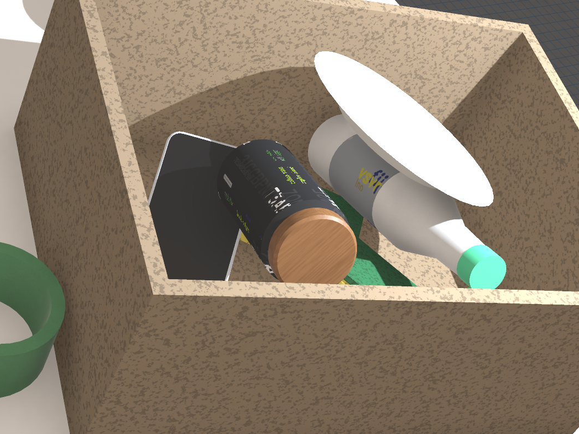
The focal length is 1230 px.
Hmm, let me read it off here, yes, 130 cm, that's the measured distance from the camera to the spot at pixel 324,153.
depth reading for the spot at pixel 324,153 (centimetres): 130
